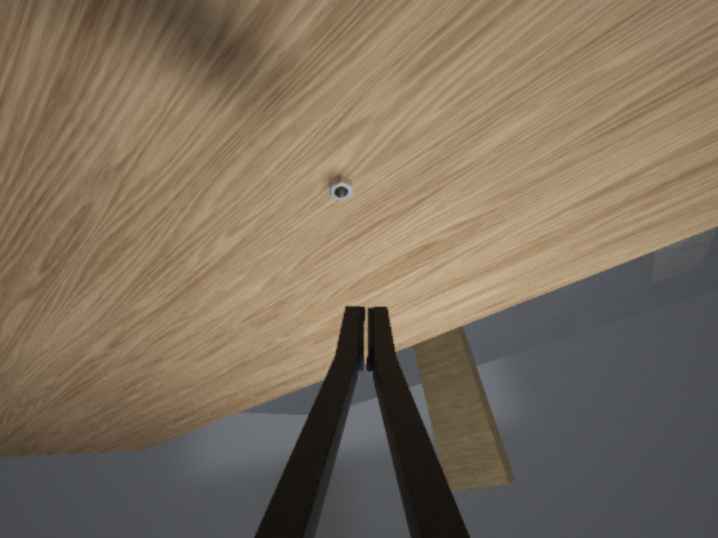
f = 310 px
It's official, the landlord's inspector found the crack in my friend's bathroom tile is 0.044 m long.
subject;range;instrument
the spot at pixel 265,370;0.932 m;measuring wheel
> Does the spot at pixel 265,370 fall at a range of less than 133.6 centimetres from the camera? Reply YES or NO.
YES
